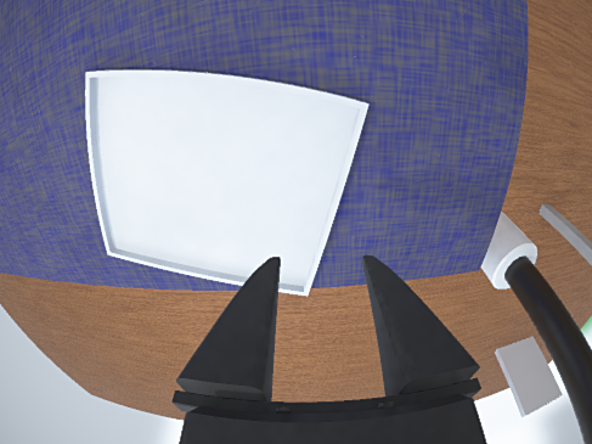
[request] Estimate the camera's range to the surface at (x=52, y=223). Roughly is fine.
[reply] approx. 29cm
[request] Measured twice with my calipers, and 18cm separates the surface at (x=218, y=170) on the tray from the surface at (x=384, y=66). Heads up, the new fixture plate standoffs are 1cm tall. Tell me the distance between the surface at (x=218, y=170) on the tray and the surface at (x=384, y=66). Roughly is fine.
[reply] 18cm
